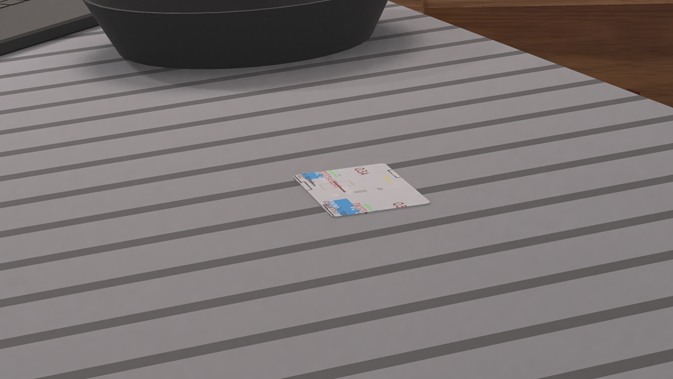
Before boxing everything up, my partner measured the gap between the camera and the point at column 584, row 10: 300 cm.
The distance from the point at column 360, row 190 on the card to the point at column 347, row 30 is 38 cm.
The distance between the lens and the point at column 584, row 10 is 300 cm.
